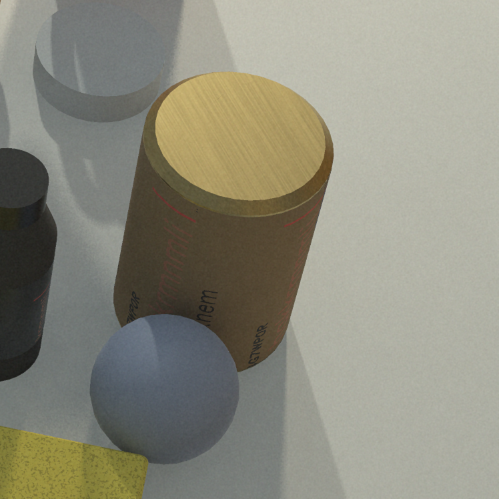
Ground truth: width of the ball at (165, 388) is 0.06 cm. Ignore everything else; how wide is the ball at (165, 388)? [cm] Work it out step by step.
0.06 cm can't be right, so I'll go by the picture.
Distance from the camera ≈ 92.2 cm
Edges: (96, 358), (233, 418)
Size in the image = √((233 - 96)² + (418 - 358)²) = 150 px
Focal length ≈ 2390 px
Real size = distance from the camera × size in the image / focal length = 92.2 × 150 / 2390 = 5.8 cm
